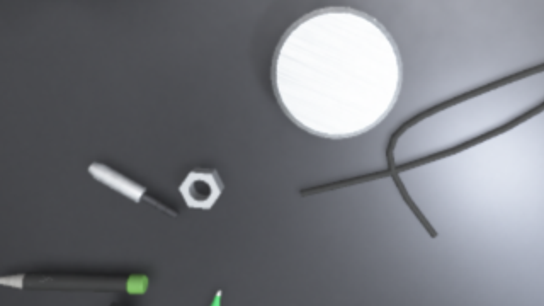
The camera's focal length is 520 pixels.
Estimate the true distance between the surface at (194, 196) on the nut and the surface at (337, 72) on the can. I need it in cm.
14 cm
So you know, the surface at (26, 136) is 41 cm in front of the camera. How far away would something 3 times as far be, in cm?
123 cm
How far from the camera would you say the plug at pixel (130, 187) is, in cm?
40 cm
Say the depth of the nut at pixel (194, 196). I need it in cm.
40 cm
